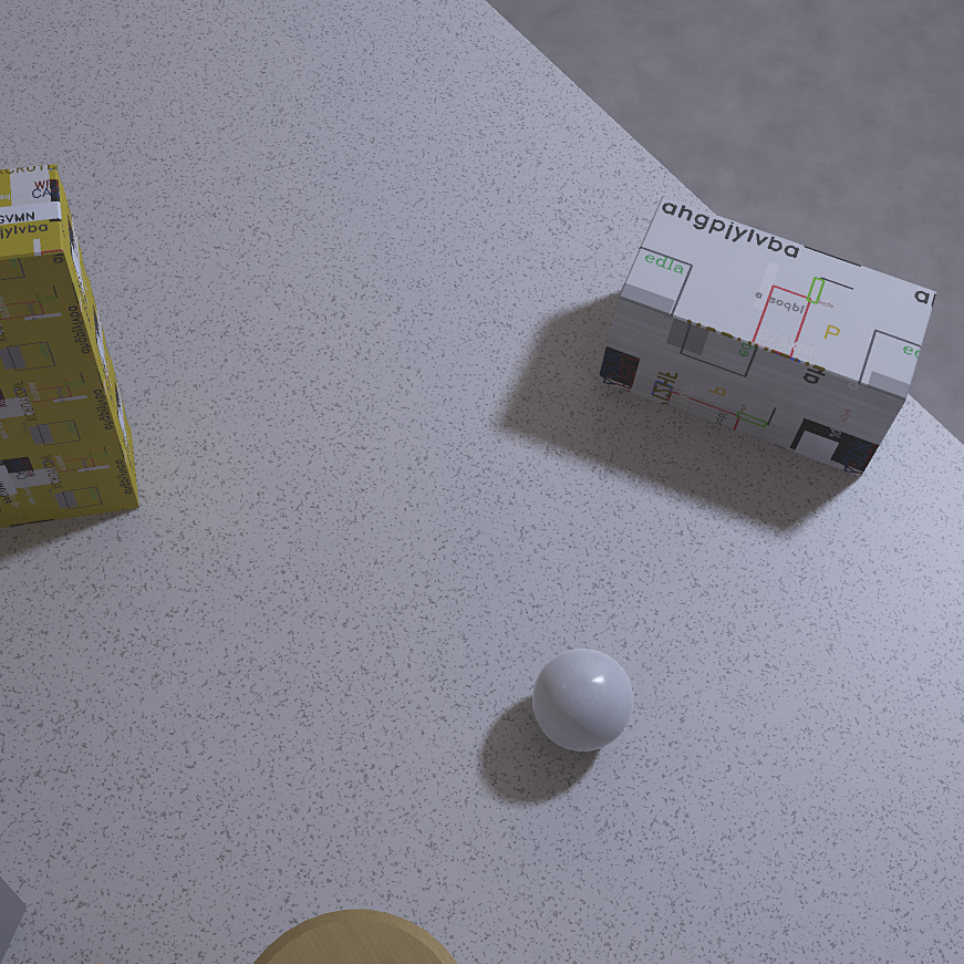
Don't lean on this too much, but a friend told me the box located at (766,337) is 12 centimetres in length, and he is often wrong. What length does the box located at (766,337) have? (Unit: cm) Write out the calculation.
Distance from the camera ~ 61.5 cm
Edges: (622, 286), (909, 387)
Span in the image = sqrt((909 - 622)**2 + (387 - 286)**2) = 304 px
Focal length ~ 1460 px
Real span = distance from the camera * span in the image / focal length = 61.5 * 304 / 1460 = 12.8 cm
